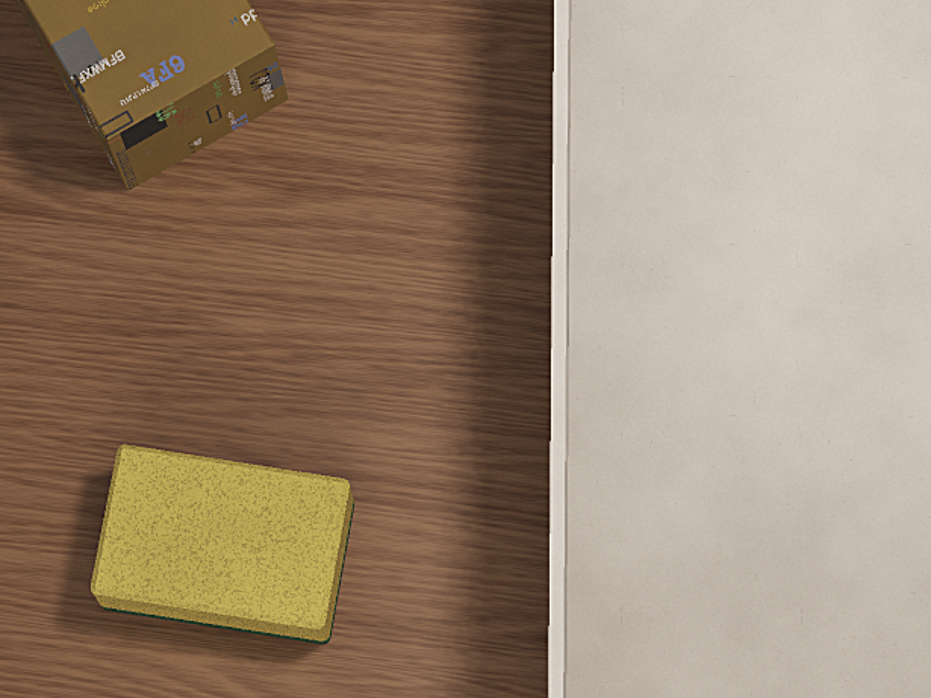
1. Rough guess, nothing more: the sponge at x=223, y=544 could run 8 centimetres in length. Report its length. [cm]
Around 9 centimetres
